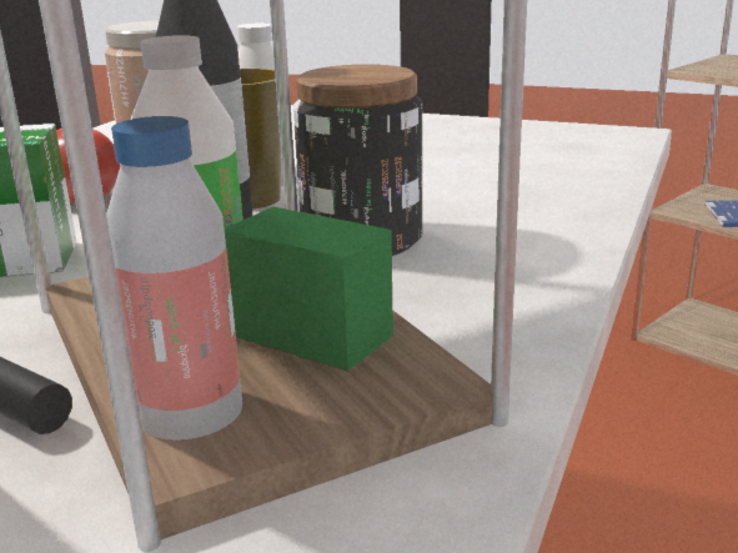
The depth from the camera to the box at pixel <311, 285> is 40.5 cm.
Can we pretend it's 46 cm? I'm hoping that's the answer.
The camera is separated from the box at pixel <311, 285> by 40.5 cm.
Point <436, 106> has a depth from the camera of 233.7 cm.
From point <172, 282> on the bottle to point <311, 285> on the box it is 8.7 cm.
